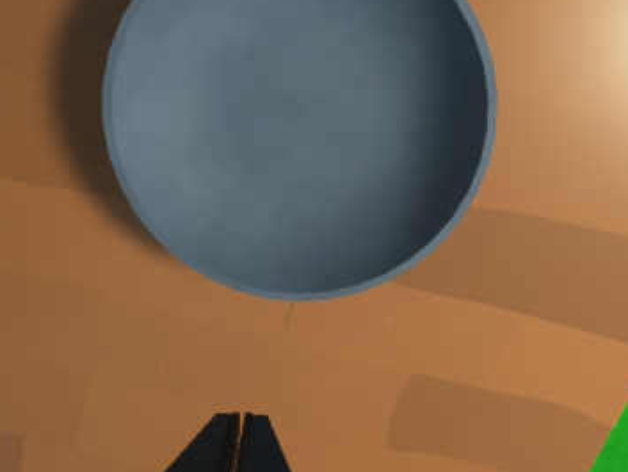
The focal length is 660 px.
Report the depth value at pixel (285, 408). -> The distance between the lens and pixel (285, 408) is 0.281 m.
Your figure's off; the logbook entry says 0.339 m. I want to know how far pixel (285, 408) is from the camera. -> The range from the camera to pixel (285, 408) is 0.339 m.
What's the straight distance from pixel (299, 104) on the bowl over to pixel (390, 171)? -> The Euclidean distance from pixel (299, 104) on the bowl to pixel (390, 171) measures 0.049 m.
